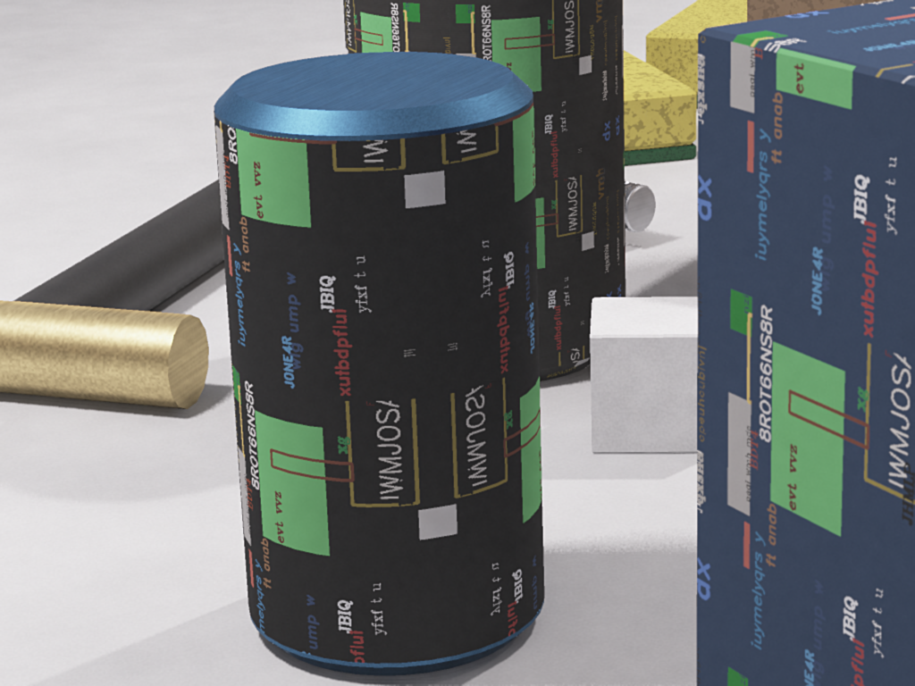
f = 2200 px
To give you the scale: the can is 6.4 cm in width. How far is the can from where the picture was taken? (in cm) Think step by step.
Physical size ≈ 6.4 cm (as stated)
Edge pixels: (232, 369), (539, 357)
Apparent size = √((539 − 232)² + (369 − 357)²) = 307 px
Distance from the camera = focal length × physical size ÷ apparent size = 2200 × 6.4 ÷ 307 = 45.9 cm
